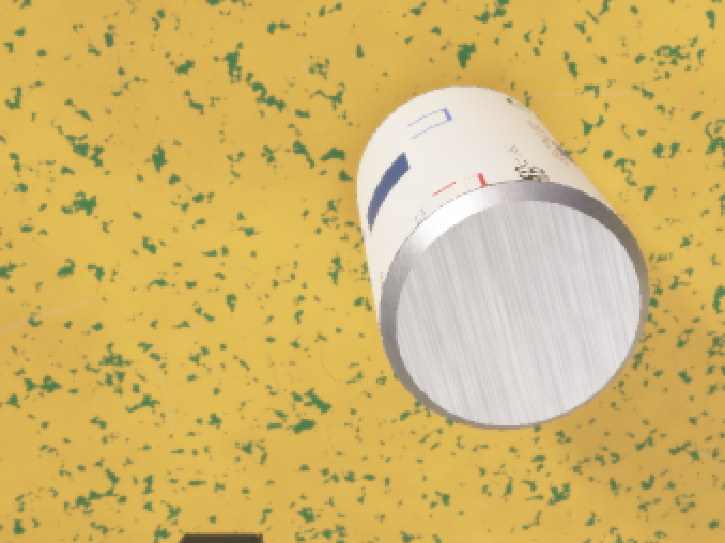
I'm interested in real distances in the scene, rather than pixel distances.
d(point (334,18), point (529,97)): 7.4 centimetres.
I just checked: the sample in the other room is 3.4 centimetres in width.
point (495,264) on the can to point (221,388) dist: 16.6 centimetres.
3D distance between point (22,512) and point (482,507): 17.8 centimetres.
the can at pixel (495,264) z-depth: 26.1 centimetres.
